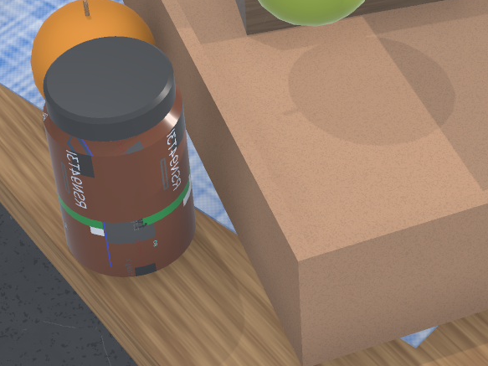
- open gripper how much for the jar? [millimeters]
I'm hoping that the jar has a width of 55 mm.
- 65 mm.
